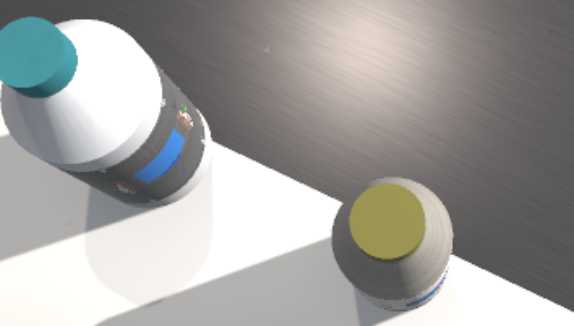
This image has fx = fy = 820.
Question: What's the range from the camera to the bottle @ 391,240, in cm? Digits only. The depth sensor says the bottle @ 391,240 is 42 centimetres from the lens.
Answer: 42

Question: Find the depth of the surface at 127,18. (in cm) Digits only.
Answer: 68

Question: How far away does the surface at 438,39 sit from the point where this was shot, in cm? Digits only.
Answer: 63.2

